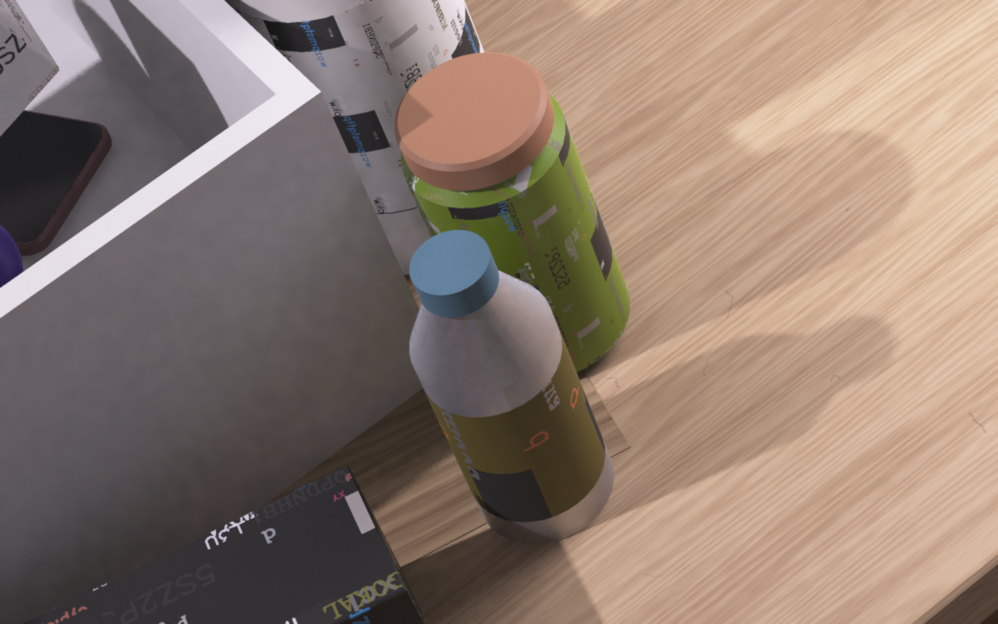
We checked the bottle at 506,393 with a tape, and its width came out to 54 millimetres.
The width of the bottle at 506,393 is 54 millimetres.
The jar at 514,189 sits 1140 millimetres from the camera.
